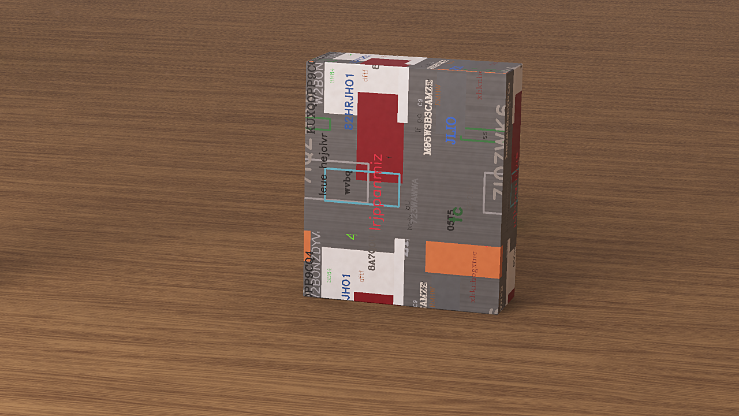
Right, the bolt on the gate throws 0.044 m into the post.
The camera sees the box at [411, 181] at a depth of 1.6 m.
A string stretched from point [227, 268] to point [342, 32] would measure 1.6 m.
